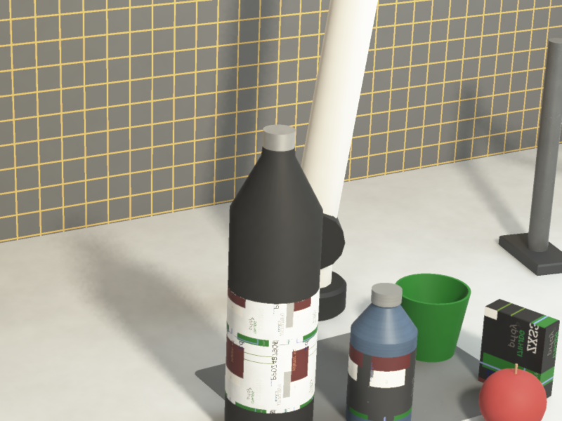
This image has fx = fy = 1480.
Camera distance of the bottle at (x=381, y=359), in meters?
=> 1.43
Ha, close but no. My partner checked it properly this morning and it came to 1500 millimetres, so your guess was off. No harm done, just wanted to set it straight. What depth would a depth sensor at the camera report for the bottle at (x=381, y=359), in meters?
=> 1.5
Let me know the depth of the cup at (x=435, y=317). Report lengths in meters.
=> 1.66
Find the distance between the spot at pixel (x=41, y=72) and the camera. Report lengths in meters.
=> 1.92
